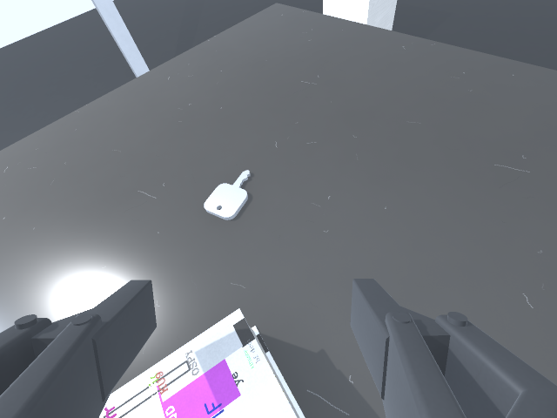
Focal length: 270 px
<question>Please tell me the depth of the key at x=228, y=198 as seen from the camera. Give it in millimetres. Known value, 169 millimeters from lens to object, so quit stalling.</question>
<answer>169 millimeters from the camera.</answer>
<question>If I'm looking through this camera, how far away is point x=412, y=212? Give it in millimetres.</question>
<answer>It's 149 millimeters away.</answer>
